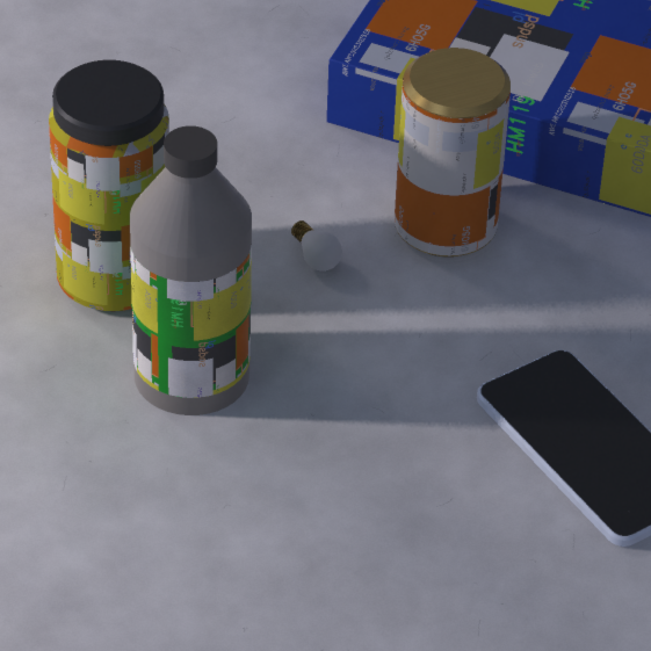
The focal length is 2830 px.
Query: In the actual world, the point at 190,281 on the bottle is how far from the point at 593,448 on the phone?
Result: Roughly 0.26m
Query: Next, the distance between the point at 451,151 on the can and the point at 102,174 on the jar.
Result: Roughly 0.22m
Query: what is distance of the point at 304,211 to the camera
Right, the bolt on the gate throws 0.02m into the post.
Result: Roughly 1.81m
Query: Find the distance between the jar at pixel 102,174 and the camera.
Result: Roughly 1.66m
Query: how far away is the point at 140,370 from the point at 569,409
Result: Roughly 0.26m
